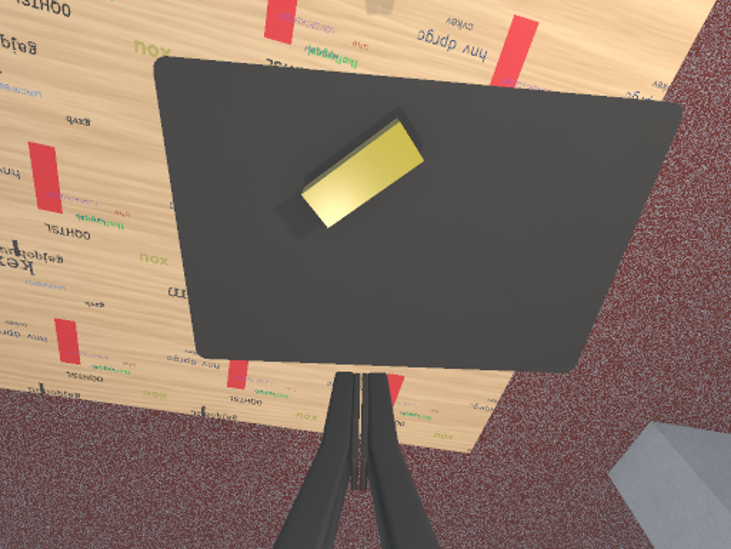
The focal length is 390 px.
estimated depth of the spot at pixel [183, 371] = 498 millimetres
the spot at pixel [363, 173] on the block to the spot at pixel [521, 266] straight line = 217 millimetres
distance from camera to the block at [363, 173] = 361 millimetres
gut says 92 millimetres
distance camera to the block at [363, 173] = 361 millimetres
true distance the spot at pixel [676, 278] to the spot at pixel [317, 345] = 1236 millimetres
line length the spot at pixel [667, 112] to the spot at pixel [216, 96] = 426 millimetres
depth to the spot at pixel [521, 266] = 444 millimetres
